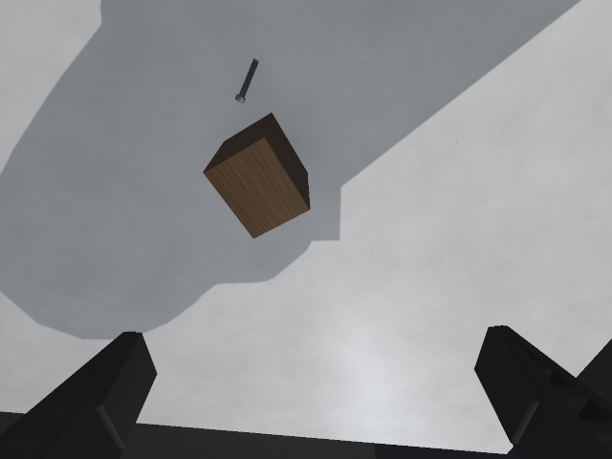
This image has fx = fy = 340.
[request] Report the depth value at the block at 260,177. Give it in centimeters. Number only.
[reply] 17.8
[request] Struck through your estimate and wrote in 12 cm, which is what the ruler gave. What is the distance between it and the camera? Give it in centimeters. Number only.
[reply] 12
